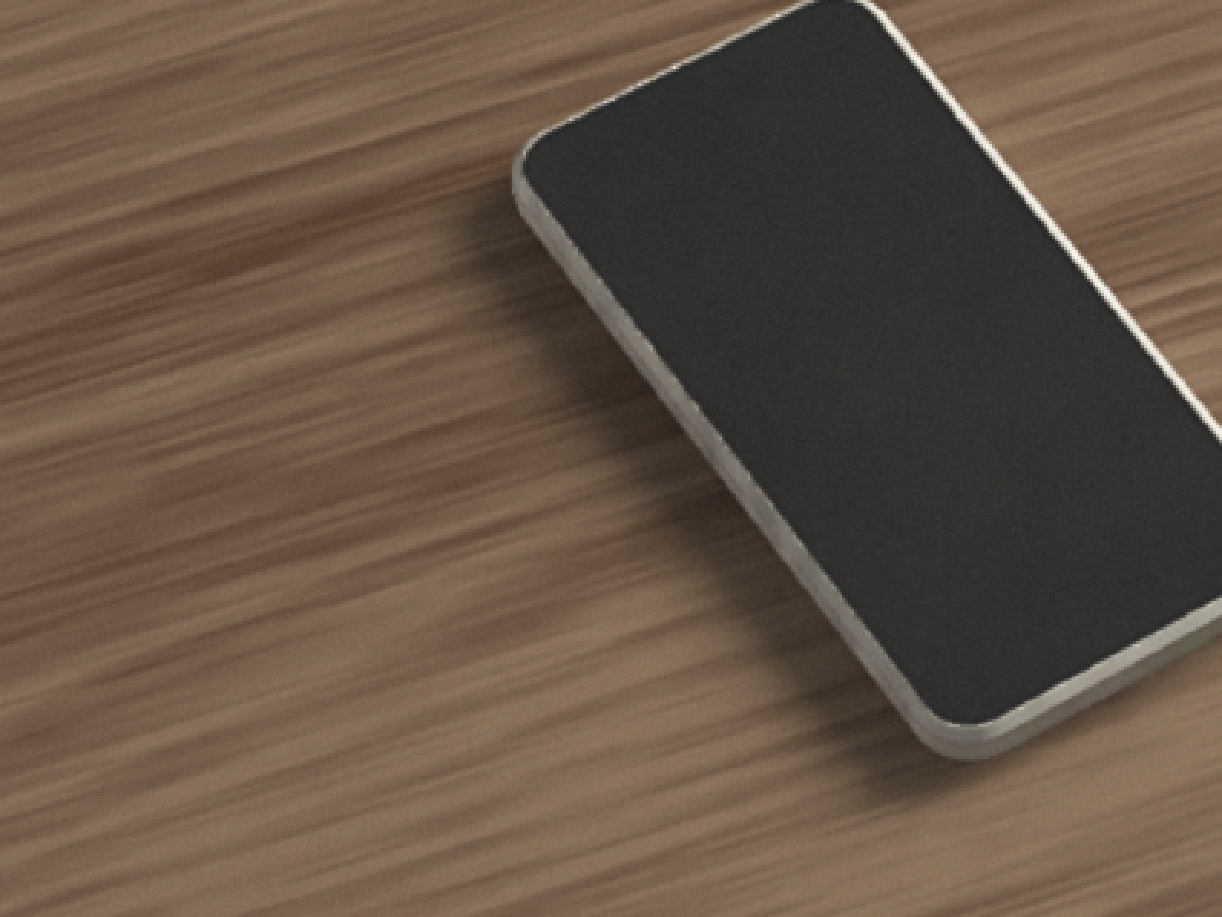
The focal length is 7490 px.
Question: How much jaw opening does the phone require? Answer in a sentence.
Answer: It's about 7 cm across.

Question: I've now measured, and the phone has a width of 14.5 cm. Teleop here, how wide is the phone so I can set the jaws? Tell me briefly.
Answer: 14.5 cm

